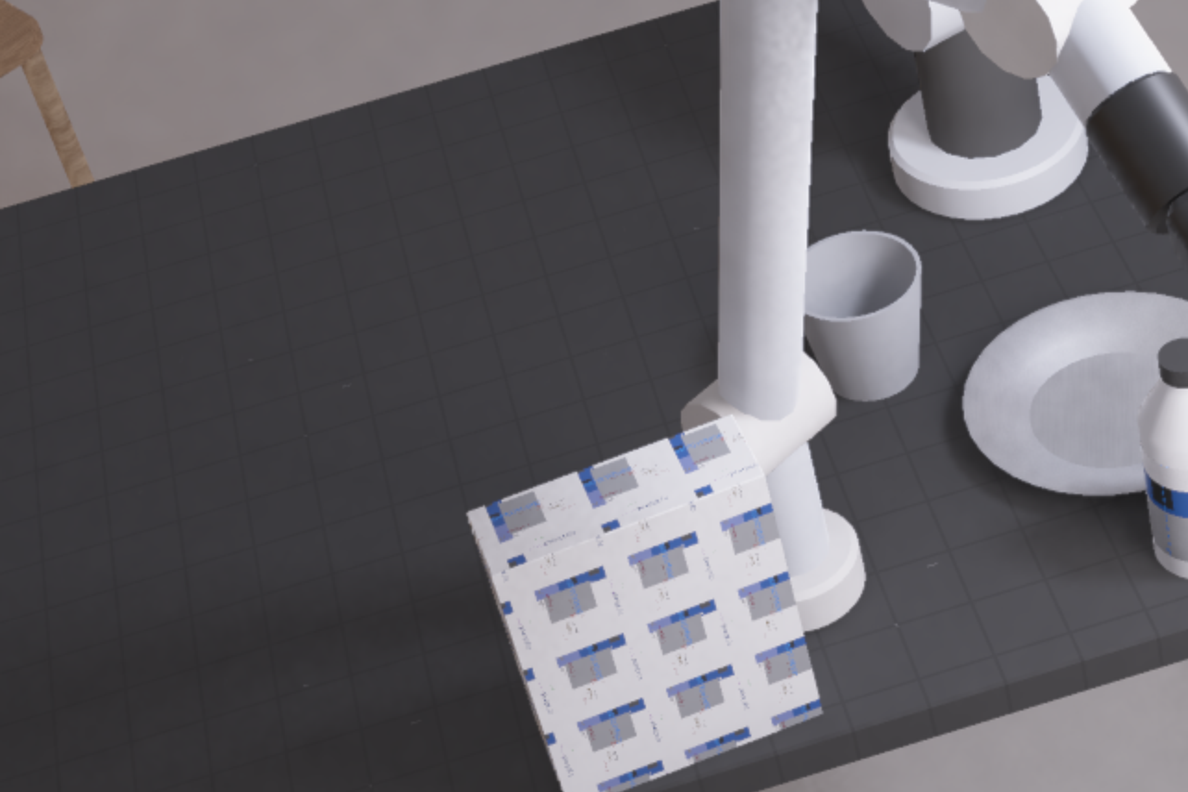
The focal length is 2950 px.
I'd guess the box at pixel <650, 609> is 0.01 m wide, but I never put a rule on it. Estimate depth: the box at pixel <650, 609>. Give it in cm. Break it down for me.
Actual size ≈ 16.3 cm
Opposite edges: (516, 662), (785, 562)
Size in the image = sqrt((785 - 516)^2 + (662 - 562)^2) = 287 px
Distance from the camera = focal length * actual size / size in the image = 2950 * 16.3 / 287 = 167.5 cm
